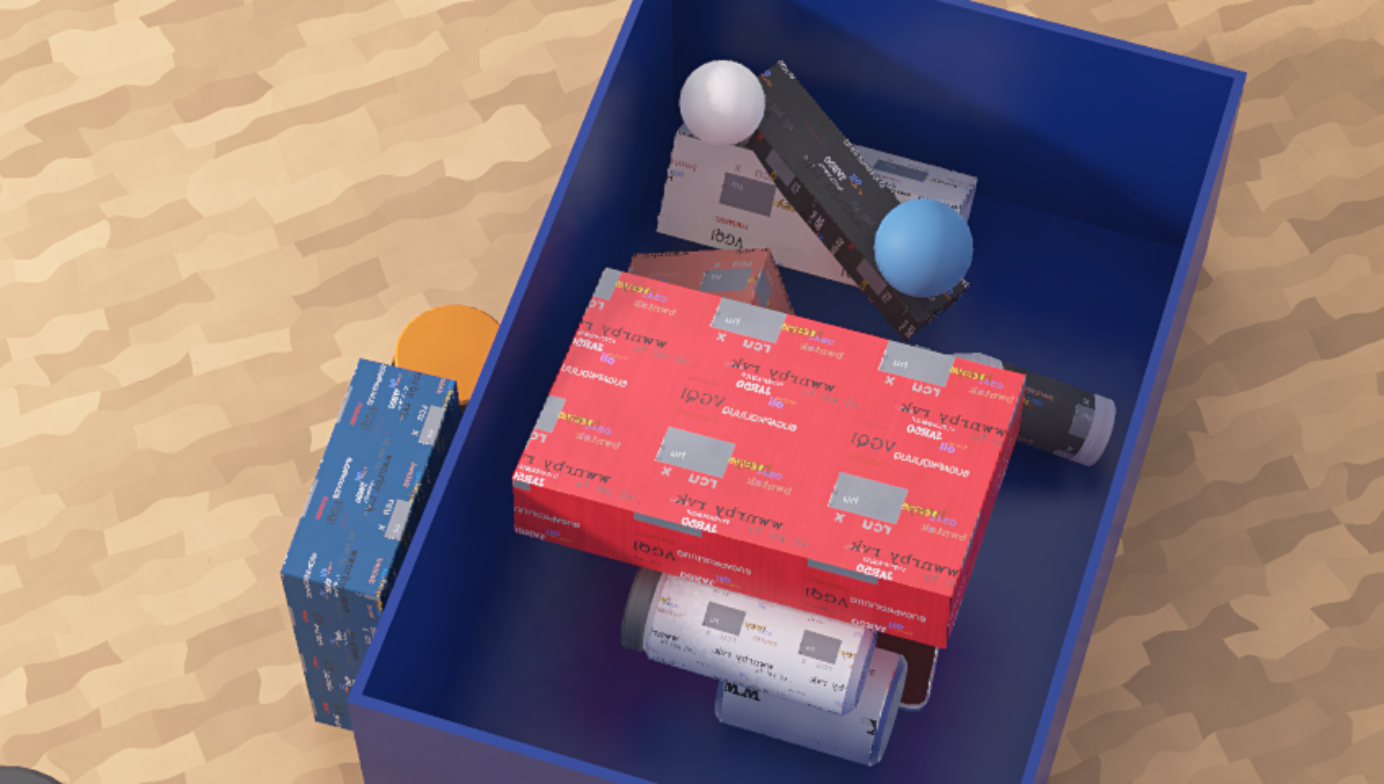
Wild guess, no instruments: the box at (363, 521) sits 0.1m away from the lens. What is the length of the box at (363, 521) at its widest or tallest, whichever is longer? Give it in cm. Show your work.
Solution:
Distance from the camera ≈ 225.2 cm
Edge pixels: (305, 681), (414, 371)
Span in the image = √((414 − 305)² + (681 − 371)²) = 329 px
Focal length ≈ 3580 px
Actual span = distance from the camera × span in the image ÷ focal length = 225.2 × 329 ÷ 3580 = 20.7 cm
